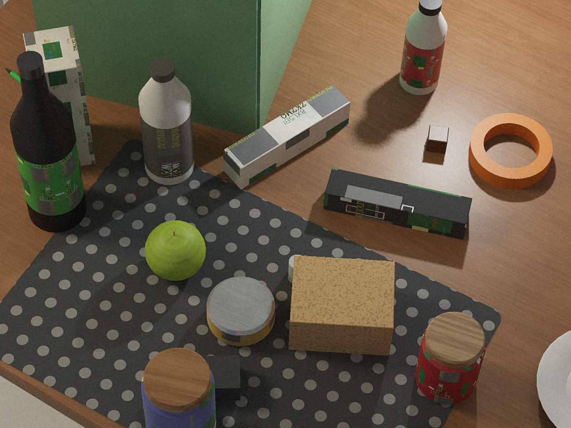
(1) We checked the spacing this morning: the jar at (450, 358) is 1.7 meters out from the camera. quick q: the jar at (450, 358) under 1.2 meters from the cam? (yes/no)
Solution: no
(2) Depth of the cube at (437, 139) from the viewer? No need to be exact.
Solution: 2 meters
